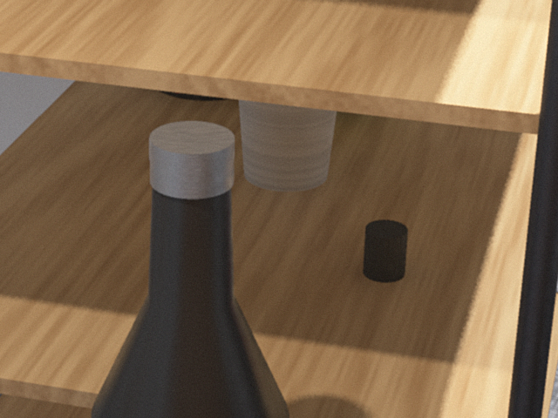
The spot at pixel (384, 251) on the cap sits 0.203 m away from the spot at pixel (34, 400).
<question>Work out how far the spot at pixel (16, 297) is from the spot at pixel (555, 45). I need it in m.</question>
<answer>0.223 m</answer>
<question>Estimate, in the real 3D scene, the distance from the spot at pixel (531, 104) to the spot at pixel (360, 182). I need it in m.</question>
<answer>0.215 m</answer>
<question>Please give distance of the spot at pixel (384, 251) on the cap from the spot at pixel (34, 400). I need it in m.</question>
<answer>0.203 m</answer>
